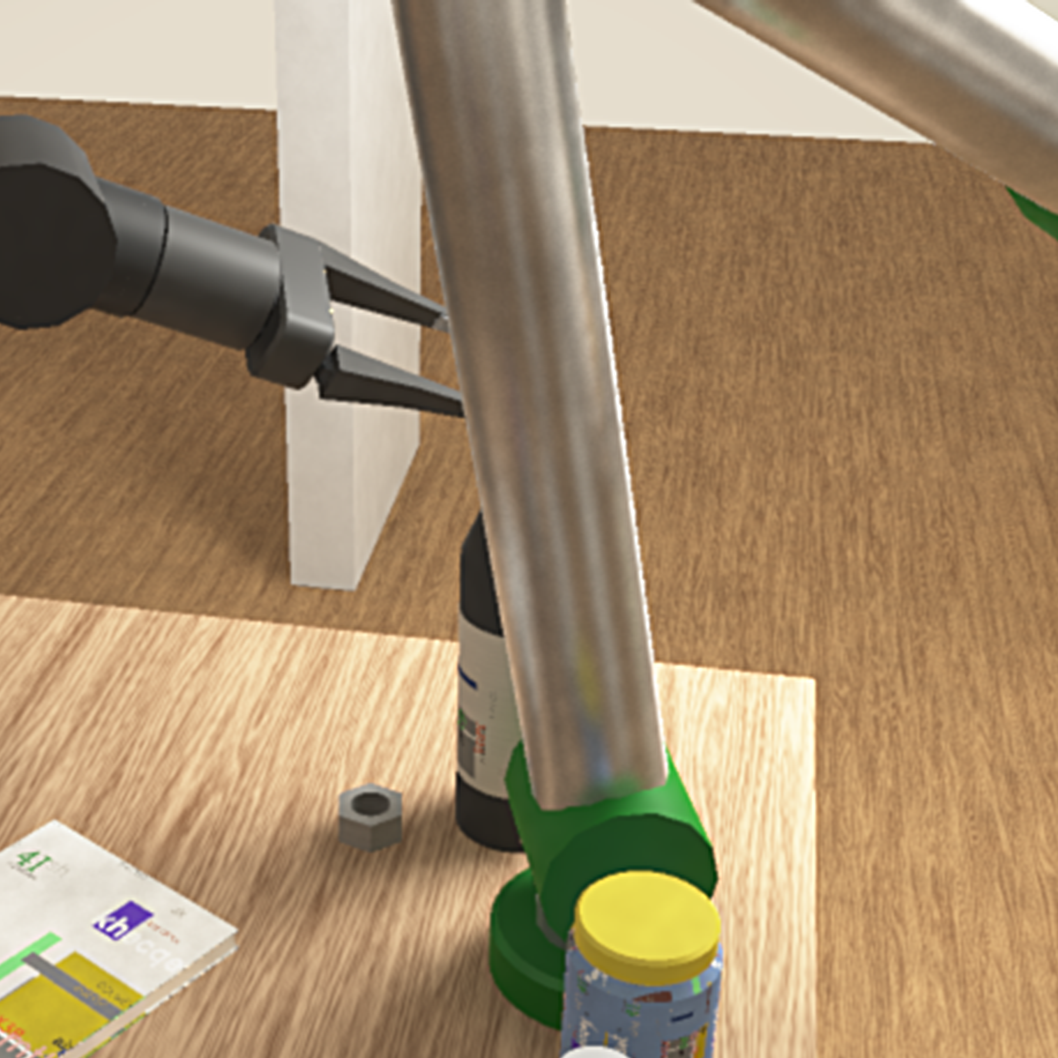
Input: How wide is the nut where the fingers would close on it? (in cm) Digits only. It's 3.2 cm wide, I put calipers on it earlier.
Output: 3.2
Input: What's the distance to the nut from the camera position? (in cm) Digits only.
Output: 96.9
